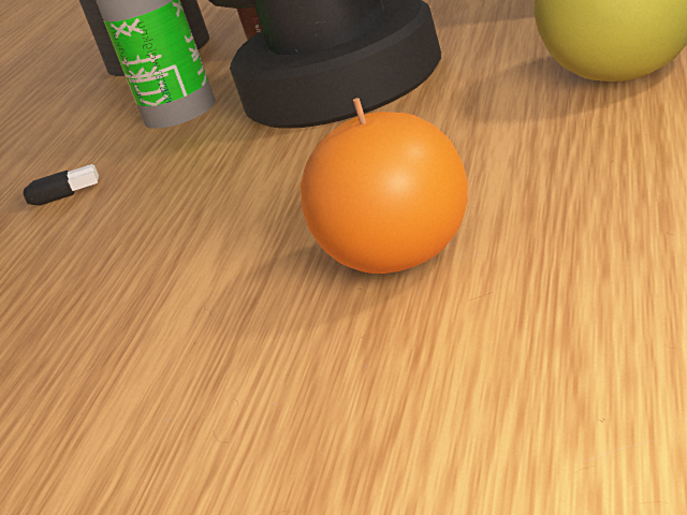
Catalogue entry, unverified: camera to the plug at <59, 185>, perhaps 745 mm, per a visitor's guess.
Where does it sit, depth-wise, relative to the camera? 656 mm
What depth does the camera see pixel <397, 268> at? 460 mm
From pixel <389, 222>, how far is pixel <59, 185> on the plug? 279 mm
